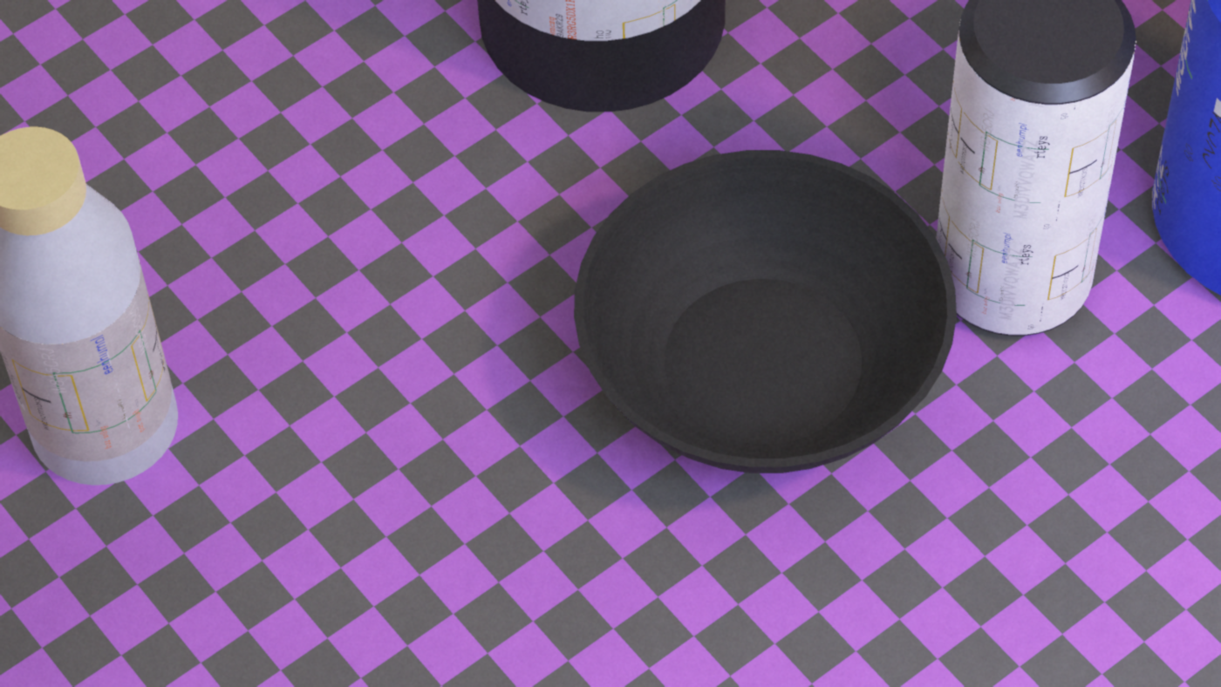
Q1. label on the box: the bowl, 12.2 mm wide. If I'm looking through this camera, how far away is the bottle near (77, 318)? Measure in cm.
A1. about 94.6 centimeters

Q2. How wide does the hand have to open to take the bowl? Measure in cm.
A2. 12.2 mm can't be right. It looks like about 12.2 centimeters.

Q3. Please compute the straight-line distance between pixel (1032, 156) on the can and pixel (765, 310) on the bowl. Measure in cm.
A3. about 12.7 centimeters

